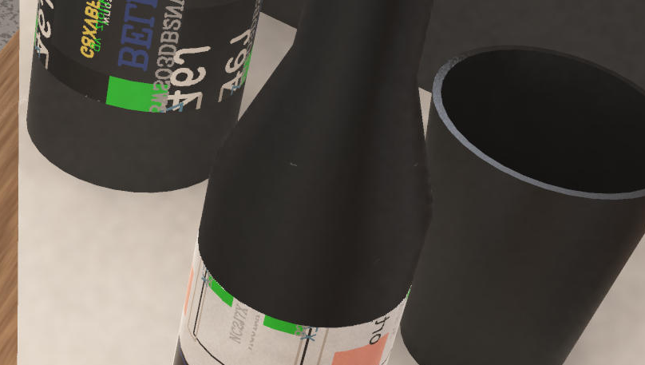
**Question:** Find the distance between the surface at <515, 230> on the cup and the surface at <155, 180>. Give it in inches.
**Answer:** approx. 6.8 in

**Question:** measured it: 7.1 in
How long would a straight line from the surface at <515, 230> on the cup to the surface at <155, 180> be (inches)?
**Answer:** 7.1 in

